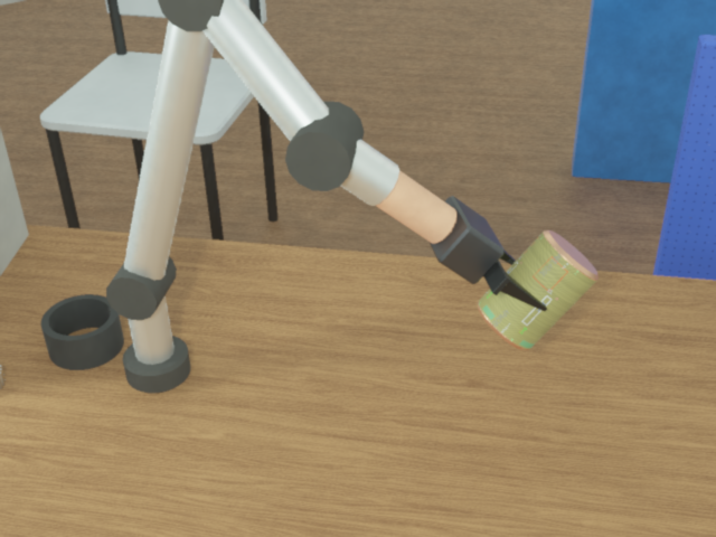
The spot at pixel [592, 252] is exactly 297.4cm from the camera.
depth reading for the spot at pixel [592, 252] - 297.4cm.
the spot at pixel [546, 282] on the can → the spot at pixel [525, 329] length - 6.6cm.
